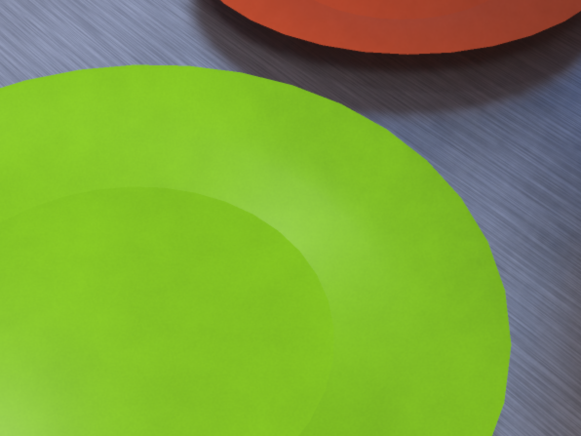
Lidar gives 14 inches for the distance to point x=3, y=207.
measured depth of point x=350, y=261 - 13.2 inches
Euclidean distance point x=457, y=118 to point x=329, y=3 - 3.2 inches
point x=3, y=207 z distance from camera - 14 inches
